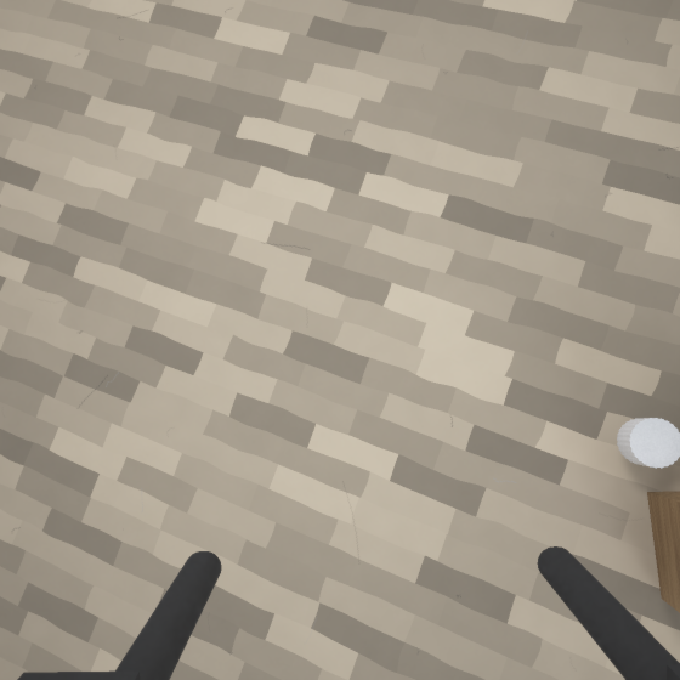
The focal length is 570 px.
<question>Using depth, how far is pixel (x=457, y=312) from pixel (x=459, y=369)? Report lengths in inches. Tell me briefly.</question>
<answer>Looks like 1.2 in.</answer>
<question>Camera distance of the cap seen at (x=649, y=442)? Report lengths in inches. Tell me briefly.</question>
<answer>The depth is 9.8 in.</answer>
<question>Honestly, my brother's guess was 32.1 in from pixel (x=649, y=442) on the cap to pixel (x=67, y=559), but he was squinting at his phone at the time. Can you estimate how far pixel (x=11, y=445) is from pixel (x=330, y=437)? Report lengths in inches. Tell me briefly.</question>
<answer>My estimate is 7.4 in.</answer>
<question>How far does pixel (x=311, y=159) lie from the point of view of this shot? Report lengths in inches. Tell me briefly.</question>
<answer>About 12.5 in from the camera.</answer>
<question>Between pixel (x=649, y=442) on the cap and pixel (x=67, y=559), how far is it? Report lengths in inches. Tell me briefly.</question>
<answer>Around 11.8 in.</answer>
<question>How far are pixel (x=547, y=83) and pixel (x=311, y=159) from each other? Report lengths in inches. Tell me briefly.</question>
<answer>They're about 5.2 in apart.</answer>
